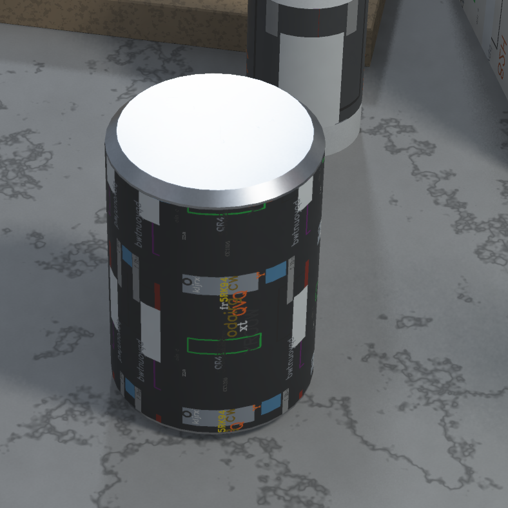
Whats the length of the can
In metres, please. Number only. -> 0.126
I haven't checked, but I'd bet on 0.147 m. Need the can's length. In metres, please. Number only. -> 0.126
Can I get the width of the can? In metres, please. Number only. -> 0.072
